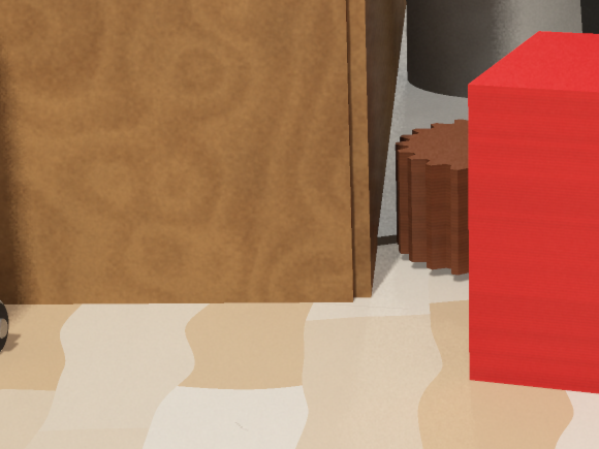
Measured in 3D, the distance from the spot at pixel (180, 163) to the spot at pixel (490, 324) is 7.6cm.
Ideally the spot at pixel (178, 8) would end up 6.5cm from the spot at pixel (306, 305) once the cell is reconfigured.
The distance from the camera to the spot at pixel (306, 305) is 36.4cm.
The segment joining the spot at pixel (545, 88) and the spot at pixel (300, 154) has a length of 6.8cm.
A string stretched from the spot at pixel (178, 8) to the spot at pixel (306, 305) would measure 6.3cm.
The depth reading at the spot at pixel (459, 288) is 37.1cm.
